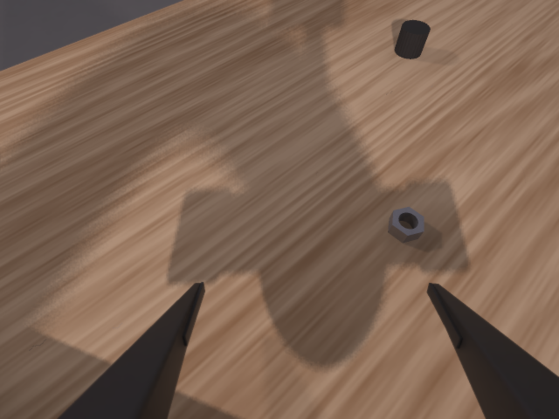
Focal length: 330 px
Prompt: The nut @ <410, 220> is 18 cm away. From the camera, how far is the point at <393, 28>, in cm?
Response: around 29.5 cm

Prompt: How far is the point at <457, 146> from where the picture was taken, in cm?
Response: around 21.6 cm

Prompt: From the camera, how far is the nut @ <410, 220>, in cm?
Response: 18 cm

